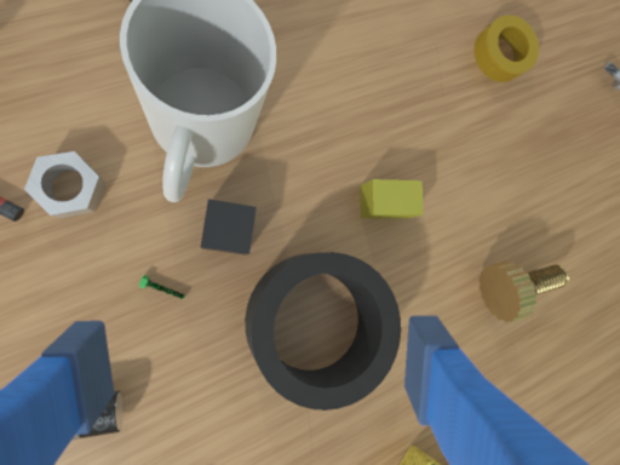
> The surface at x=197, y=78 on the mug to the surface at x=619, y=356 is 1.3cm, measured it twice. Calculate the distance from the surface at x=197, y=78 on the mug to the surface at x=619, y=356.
1.3cm can't be right. It looks like about 45.1cm.
